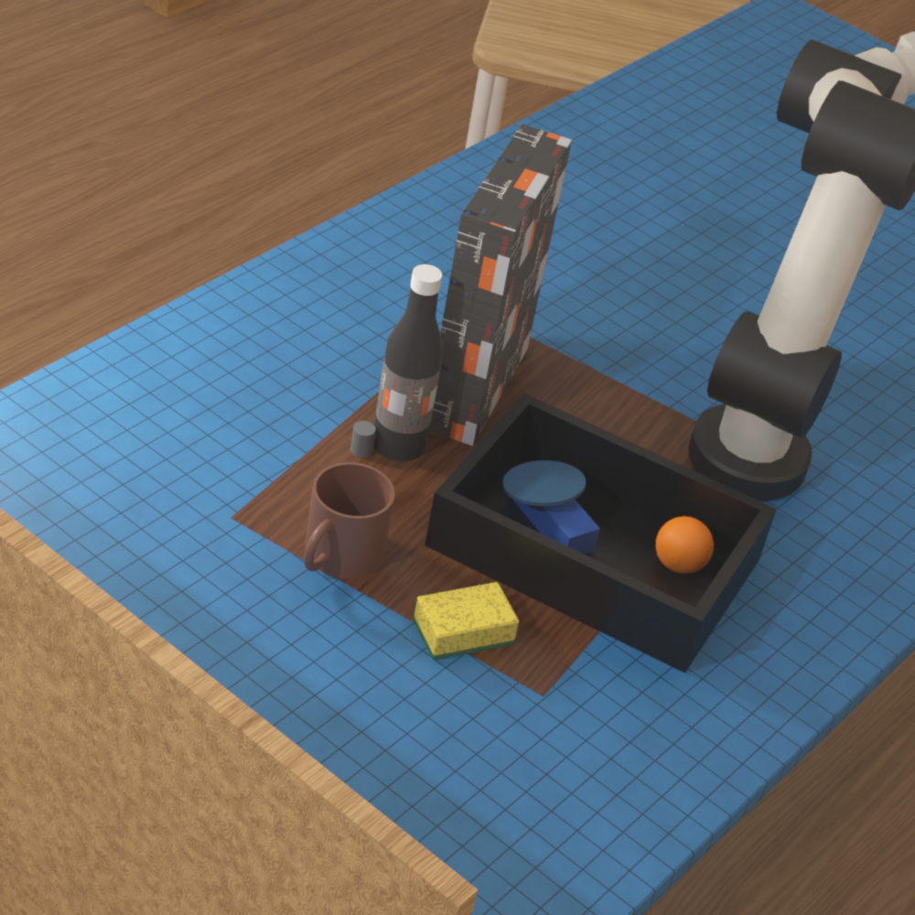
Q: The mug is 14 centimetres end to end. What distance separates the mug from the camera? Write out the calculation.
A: Physical size = 14.0 cm (your figure)
Endpoints: (342, 578), (357, 463)
Size in the image = √((357 − 342)² + (578 − 463)²) = 116 px
Focal length ≈ 2020 px
Distance = focal length × physical size ÷ size in the image = 2020 × 14.0 ÷ 116 = 243.8 cm
